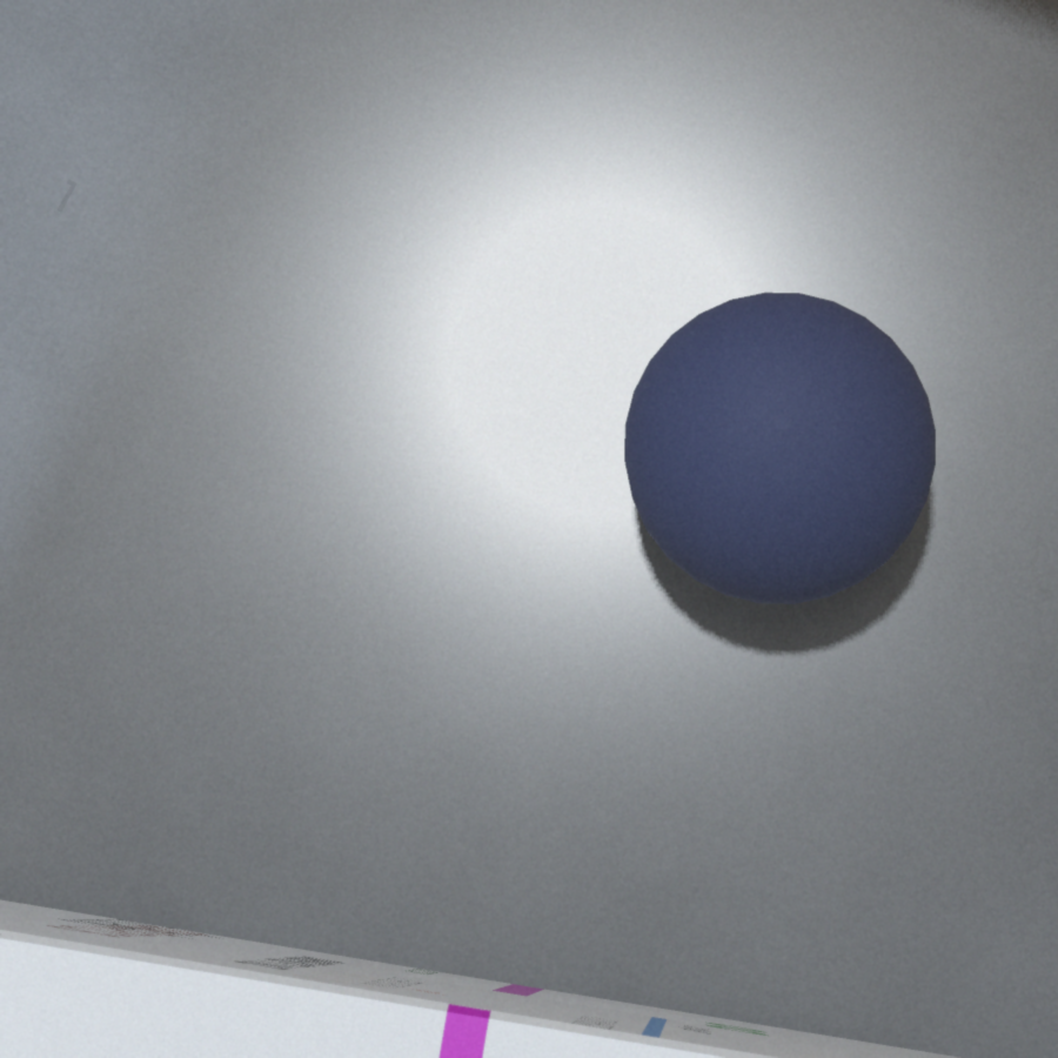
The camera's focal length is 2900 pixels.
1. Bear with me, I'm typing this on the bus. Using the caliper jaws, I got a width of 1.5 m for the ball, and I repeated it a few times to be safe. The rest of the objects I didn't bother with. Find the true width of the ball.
1.5 m can't be right. It looks like about 1.5 in.
